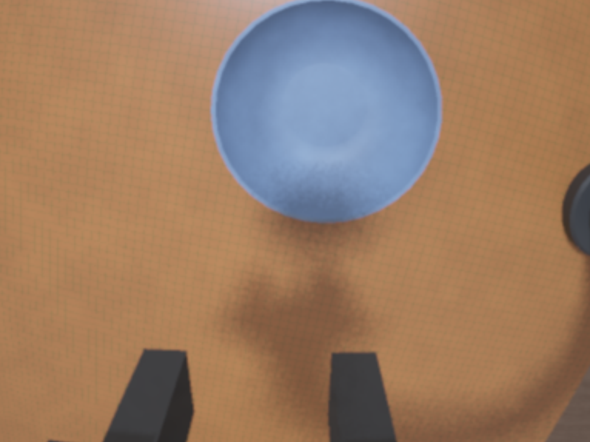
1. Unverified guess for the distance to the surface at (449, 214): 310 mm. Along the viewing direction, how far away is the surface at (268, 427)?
It's about 495 mm away.
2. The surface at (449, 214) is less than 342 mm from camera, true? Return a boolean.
False
